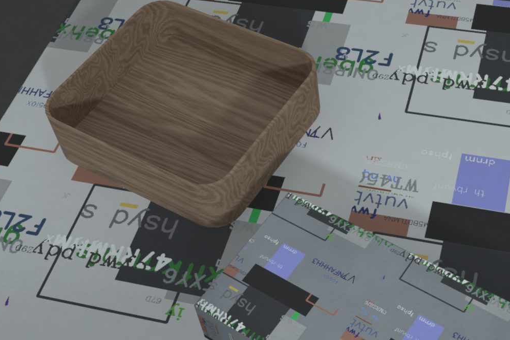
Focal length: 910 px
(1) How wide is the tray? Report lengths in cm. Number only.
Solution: 13.7
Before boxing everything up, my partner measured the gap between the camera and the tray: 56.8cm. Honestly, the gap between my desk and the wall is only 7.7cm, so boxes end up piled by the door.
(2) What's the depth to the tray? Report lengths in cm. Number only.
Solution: 56.8
